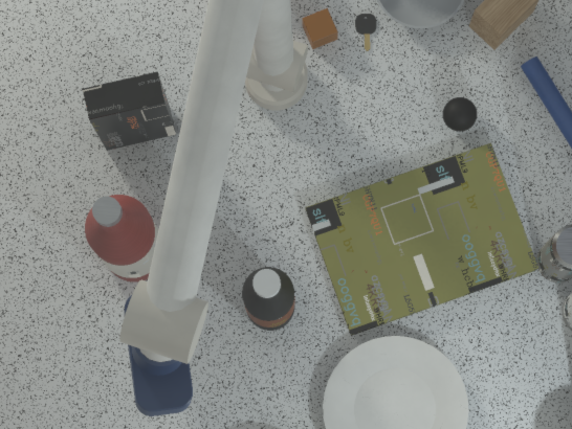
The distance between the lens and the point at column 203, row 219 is 144 cm.
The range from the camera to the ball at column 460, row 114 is 198 cm.
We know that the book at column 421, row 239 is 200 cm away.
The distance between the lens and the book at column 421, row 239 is 200 cm.
